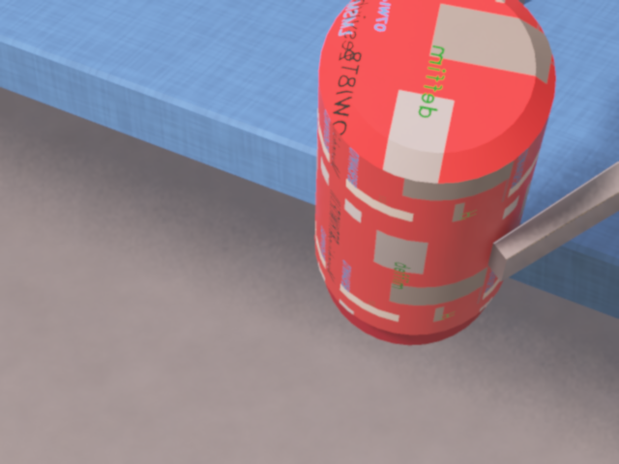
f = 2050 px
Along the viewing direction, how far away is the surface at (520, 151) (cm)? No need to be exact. 54
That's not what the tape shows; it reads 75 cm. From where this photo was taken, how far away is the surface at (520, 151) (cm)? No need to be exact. 75
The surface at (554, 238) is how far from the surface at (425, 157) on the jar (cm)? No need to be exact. 11
